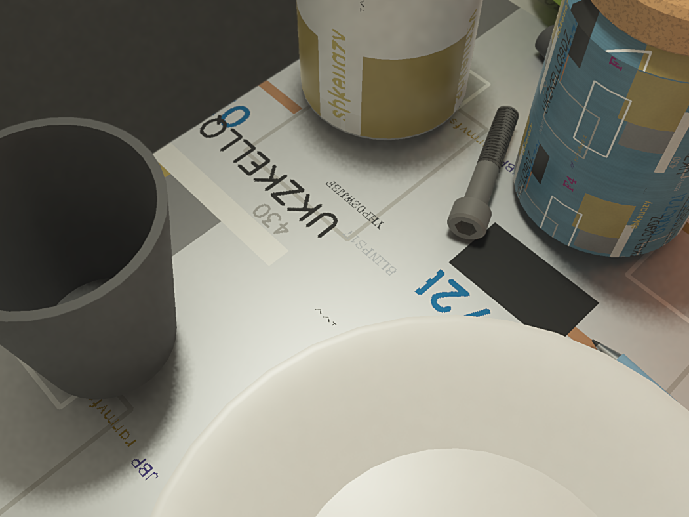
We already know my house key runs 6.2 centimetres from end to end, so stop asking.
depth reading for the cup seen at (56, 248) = 27.5 centimetres
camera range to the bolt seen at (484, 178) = 31 centimetres
